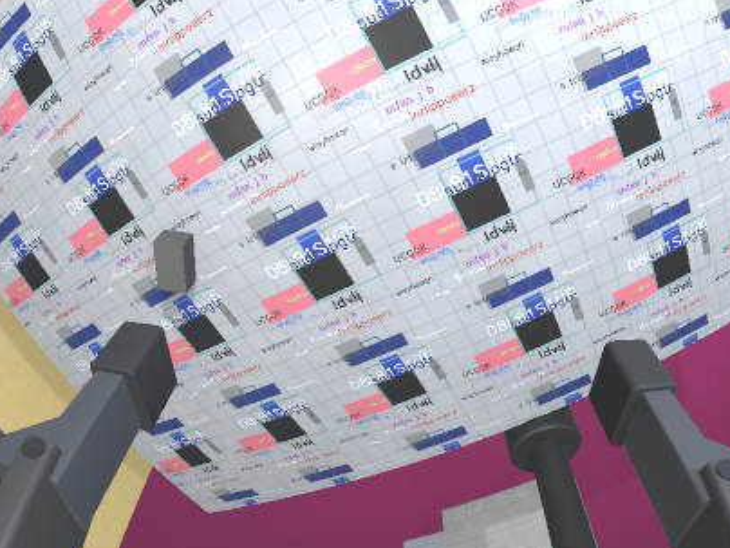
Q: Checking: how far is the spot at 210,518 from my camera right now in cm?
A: Roughly 186.9 centimetres.
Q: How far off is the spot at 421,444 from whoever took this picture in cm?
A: Roughly 54.5 centimetres.
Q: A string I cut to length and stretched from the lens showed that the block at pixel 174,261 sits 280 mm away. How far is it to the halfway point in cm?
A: 14 centimetres.
